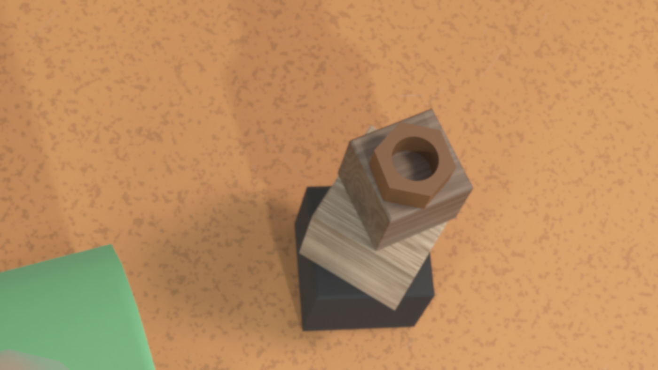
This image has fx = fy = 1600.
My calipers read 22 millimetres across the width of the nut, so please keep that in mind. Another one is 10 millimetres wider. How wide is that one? 32 millimetres
